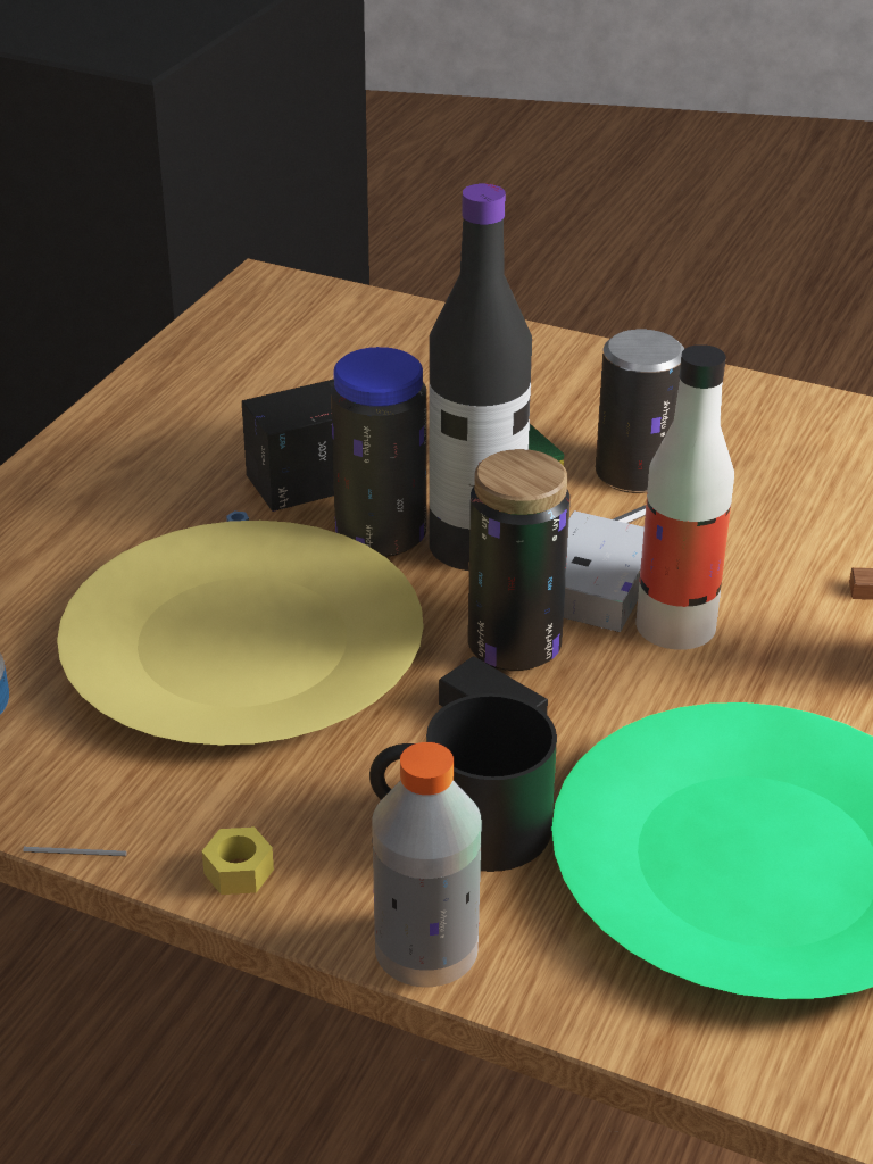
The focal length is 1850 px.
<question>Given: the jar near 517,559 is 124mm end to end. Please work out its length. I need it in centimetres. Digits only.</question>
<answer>12.4</answer>
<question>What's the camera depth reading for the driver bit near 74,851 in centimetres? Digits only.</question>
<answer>91.9</answer>
